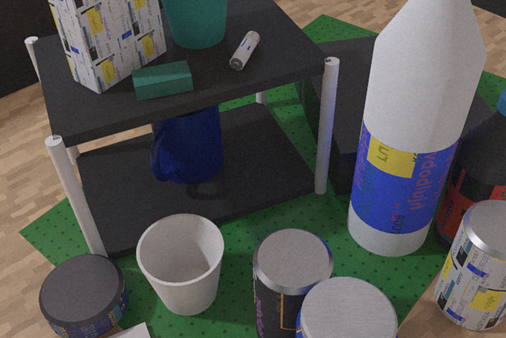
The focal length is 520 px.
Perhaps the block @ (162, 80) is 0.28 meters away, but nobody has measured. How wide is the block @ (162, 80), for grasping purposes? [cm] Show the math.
Depth ~ 48.6 cm
Opposite edges: (159, 64), (165, 95)
Size in the image = sqrt((165 - 159)**2 + (95 - 64)**2) = 32 px
Actual size = depth * size in the image / focal length = 48.6 * 32 / 520 = 3.0 cm
